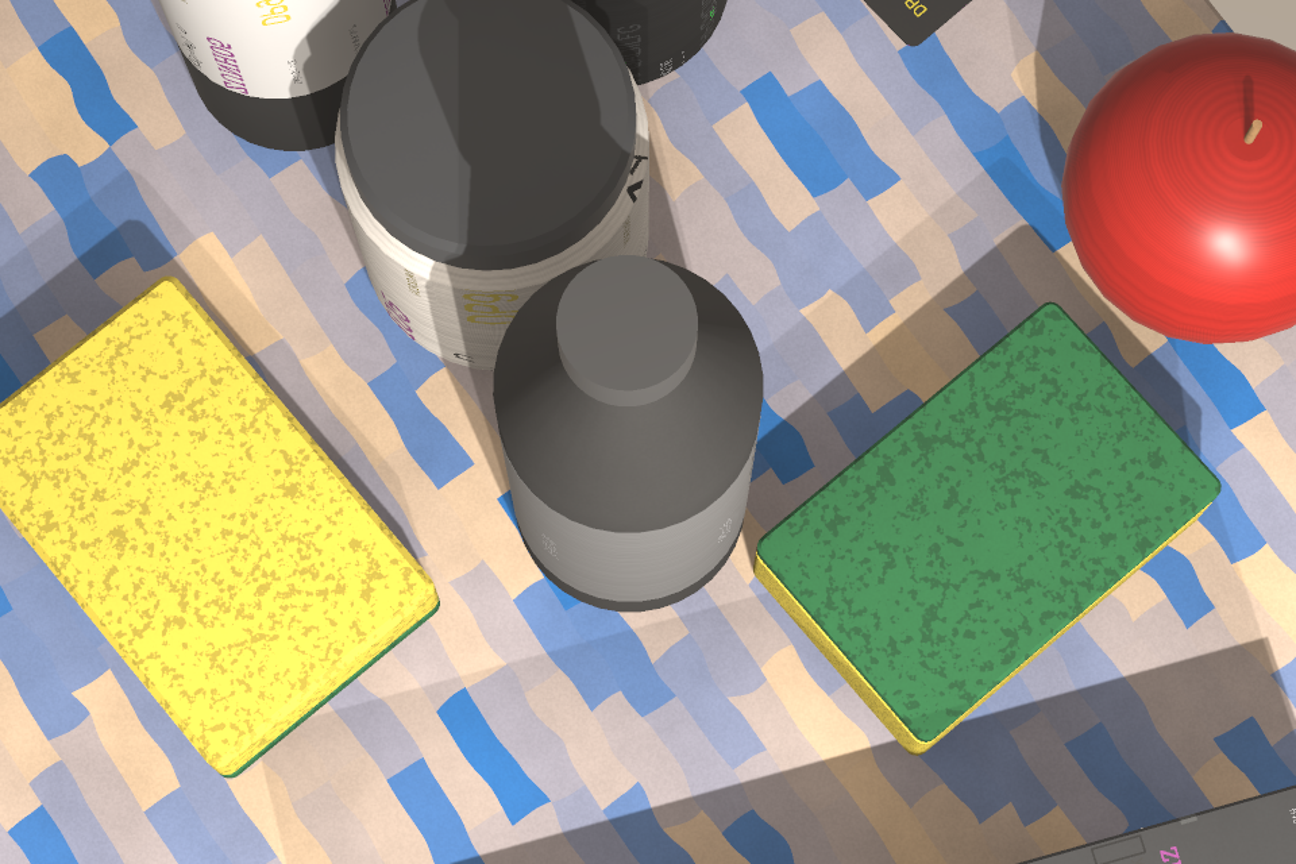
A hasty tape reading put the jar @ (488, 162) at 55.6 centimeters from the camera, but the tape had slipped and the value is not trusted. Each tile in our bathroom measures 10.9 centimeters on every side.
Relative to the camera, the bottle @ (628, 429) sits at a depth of 61.1 centimeters.
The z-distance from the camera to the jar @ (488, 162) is 67.1 centimeters.
